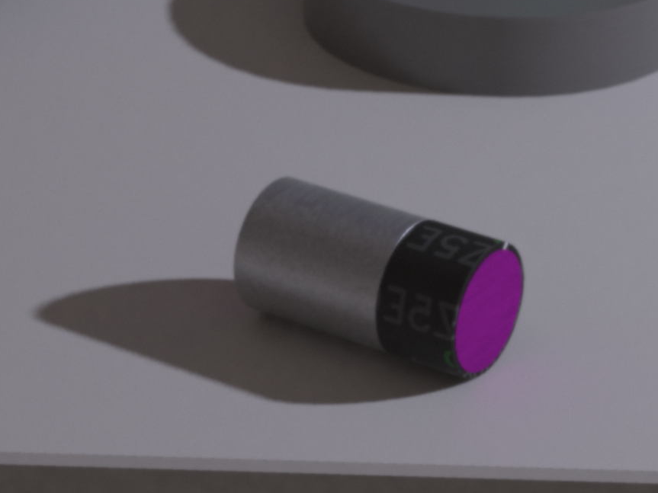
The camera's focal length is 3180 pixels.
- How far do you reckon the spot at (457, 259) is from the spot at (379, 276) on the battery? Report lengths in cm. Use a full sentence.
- The straight-line distance between the spot at (379, 276) on the battery and the spot at (457, 259) is 1.9 centimeters.
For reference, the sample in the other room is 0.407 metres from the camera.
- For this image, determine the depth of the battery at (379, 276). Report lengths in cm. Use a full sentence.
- Measured from the camera, the battery at (379, 276) is 73.3 centimeters away.
